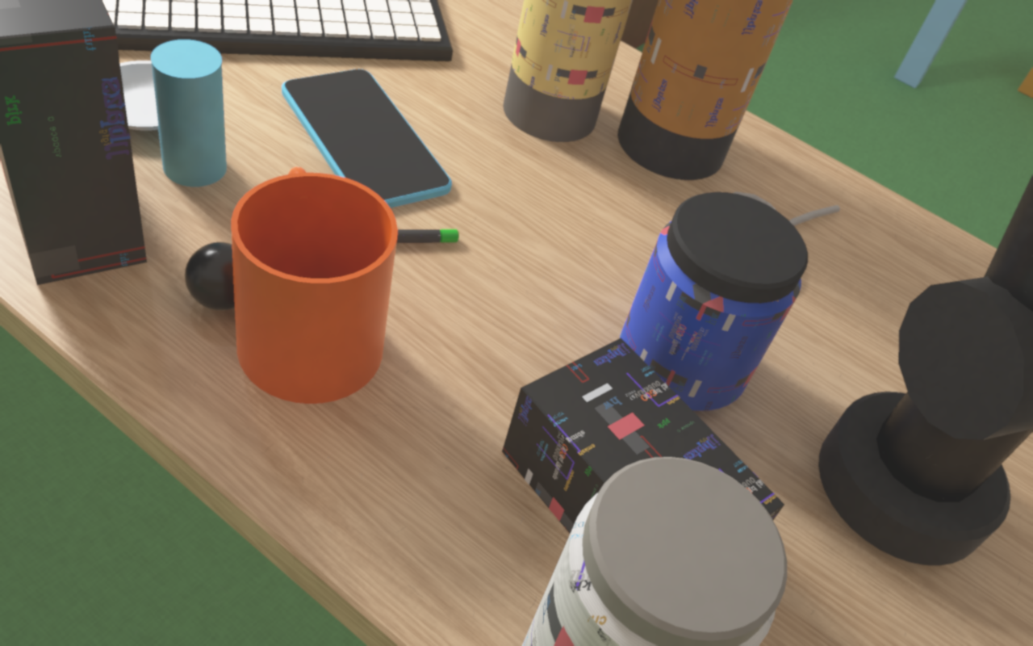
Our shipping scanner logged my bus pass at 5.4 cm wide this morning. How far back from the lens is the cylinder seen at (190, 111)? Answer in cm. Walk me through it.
Real span ≈ 4.1 cm
Opposite edges: (156, 115), (224, 111)
Apparent span = √((224 - 156)² + (115 - 111)²) = 68 px
Focal length ≈ 960 px
Depth = focal length × real span / apparent span = 960 × 4.1 / 68 = 57.9 cm
